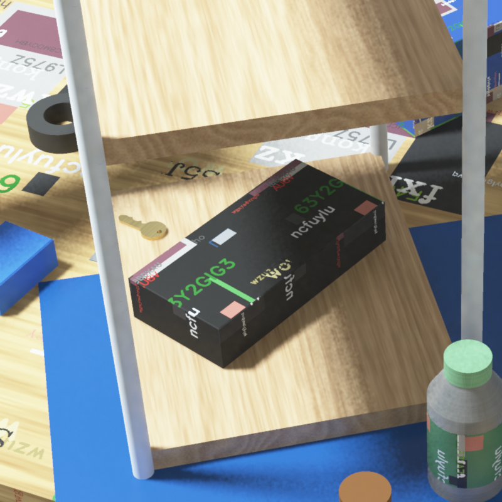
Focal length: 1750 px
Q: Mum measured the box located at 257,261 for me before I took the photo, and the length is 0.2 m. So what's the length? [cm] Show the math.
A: Real size ≈ 20.0 cm (as stated)
No estimate is needed, so the answer is 20.0 cm.
